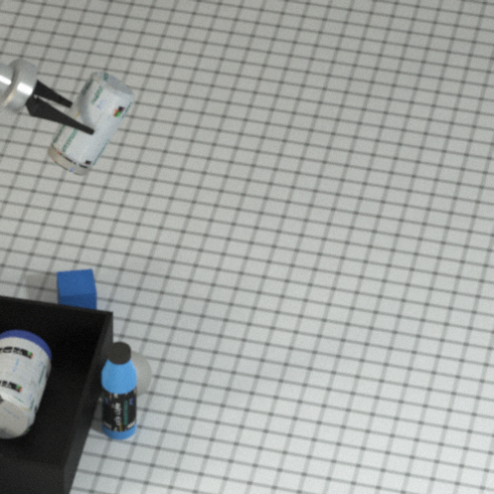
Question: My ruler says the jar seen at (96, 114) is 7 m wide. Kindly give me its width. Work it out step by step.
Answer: 7 m can't be right, so I'll go by the picture.
Distance ≈ 426.7 cm
Endpoints: (69, 110), (111, 136)
Size in pixels = √((111 − 69)² + (136 − 110)²) = 49 px
Focal length ≈ 3190 px
Physical size = distance × size in pixels / focal length = 426.7 × 49 / 3190 = 6.6 cm
